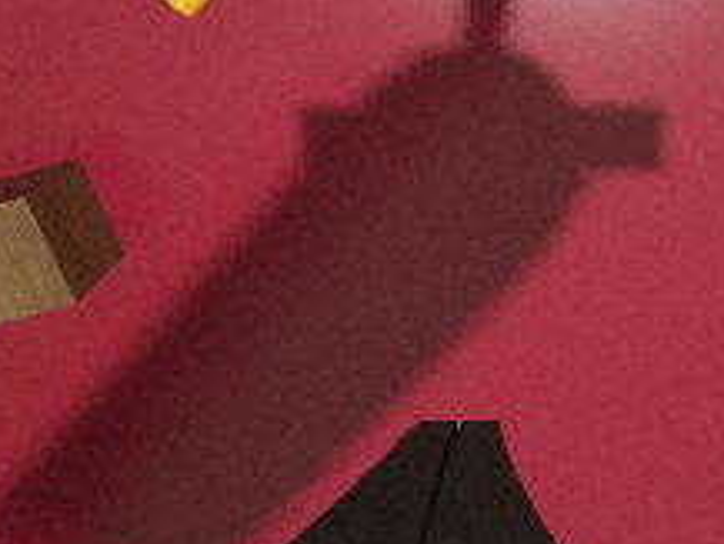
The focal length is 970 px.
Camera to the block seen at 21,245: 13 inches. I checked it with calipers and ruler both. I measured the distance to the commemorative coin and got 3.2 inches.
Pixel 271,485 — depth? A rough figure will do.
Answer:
16 inches
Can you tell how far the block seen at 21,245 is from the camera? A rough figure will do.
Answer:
13 inches
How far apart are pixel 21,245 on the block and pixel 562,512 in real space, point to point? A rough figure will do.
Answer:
9 inches
